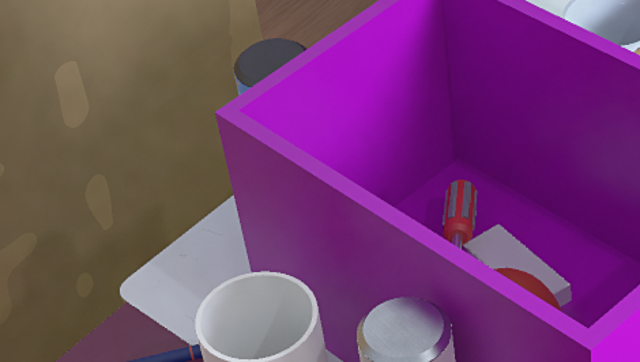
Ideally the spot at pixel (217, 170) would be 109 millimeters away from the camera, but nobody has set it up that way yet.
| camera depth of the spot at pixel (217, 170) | 1750 millimeters |
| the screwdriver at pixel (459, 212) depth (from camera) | 1123 millimeters |
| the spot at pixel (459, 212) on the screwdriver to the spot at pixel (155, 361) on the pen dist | 227 millimeters |
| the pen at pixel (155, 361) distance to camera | 1099 millimeters |
